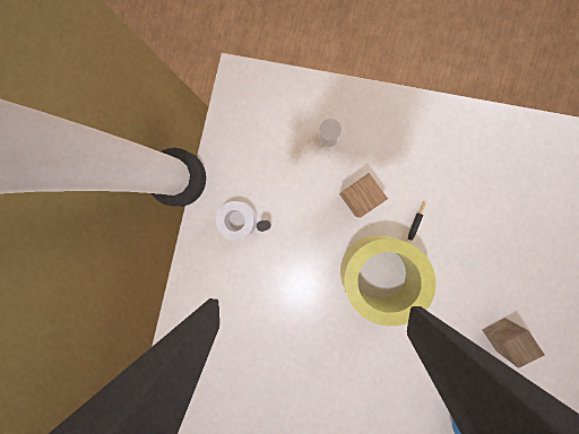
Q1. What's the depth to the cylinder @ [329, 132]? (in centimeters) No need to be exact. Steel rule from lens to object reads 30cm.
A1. 30cm

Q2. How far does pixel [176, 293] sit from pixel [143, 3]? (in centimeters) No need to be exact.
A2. approximately 173cm

